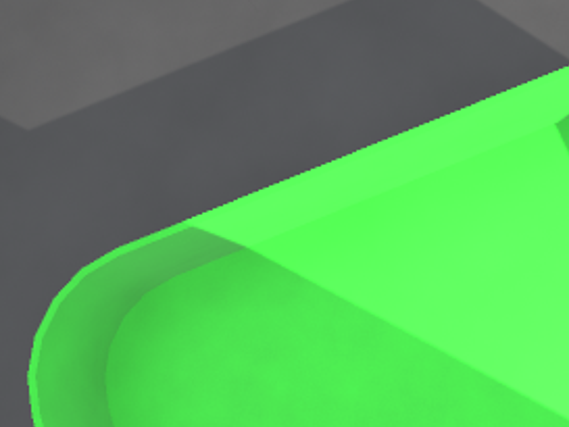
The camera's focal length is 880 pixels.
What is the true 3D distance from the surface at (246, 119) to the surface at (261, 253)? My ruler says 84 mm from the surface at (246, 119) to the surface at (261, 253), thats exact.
84 mm.

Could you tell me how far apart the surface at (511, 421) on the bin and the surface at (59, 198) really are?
Approx. 299 mm.

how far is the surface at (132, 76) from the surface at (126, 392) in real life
Approx. 194 mm.

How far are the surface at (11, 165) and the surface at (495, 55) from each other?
Approx. 305 mm.

